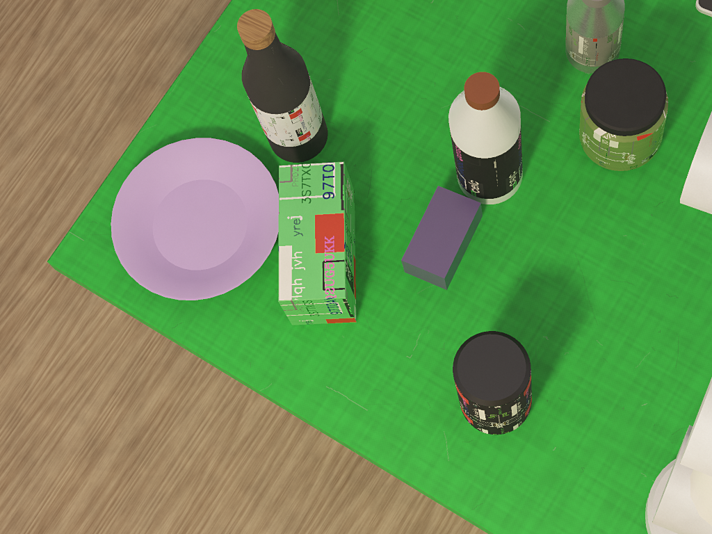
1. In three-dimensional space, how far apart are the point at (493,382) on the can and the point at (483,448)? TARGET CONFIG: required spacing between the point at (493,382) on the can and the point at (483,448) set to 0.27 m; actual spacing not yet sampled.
roughly 0.13 m
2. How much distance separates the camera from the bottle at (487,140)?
roughly 1.25 m
